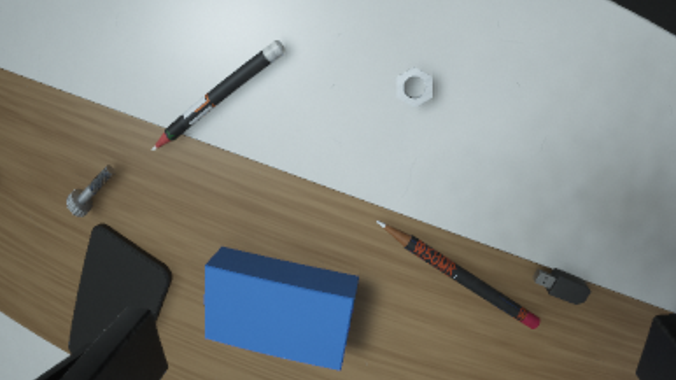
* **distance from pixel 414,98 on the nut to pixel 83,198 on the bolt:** 23.1cm
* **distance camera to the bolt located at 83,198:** 28.4cm
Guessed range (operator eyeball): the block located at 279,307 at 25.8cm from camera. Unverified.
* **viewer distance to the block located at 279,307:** 26.3cm
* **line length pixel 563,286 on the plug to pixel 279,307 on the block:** 17.5cm
